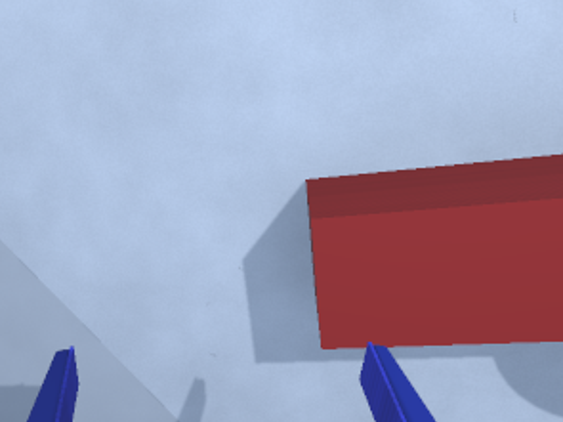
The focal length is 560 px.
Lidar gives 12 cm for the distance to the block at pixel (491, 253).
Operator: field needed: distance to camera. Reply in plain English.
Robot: The depth is 12 cm.
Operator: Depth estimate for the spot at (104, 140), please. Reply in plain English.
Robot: It's 14 cm away.
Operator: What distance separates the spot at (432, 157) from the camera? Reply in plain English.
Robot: The camera is 14.2 cm from the spot at (432, 157).
